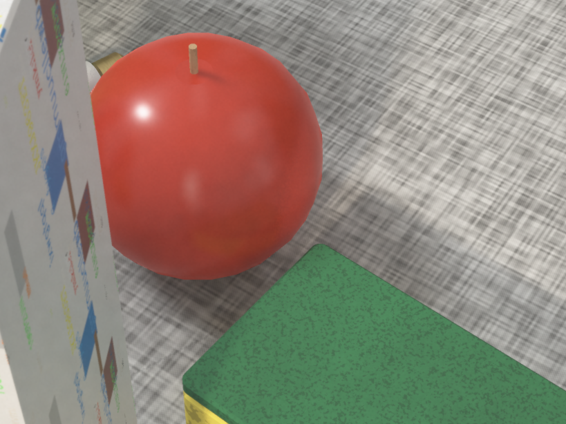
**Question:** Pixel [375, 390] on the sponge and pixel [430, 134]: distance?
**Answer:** 14.2 centimeters

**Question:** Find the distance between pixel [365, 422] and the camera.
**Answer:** 34.8 centimeters

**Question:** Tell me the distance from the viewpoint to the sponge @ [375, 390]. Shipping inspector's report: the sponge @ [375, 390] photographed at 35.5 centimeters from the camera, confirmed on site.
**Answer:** 35.5 centimeters

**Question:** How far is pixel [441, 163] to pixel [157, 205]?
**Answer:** 13 centimeters

